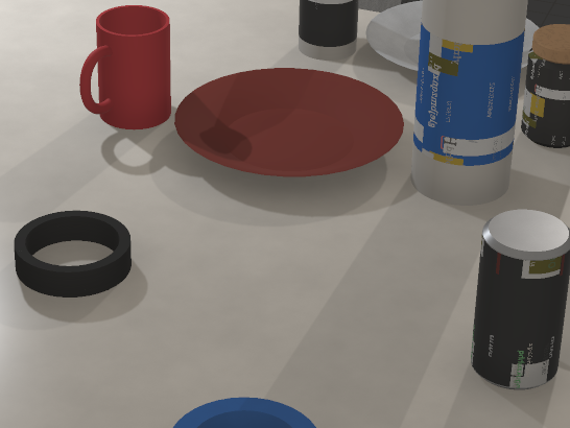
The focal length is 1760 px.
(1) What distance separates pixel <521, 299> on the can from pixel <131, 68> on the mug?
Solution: Around 0.5 m.
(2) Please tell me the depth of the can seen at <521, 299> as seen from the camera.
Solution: Around 1.26 m.
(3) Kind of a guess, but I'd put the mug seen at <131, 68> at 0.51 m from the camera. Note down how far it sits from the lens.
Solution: Around 1.61 m.
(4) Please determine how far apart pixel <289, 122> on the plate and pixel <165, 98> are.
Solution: Around 0.12 m.
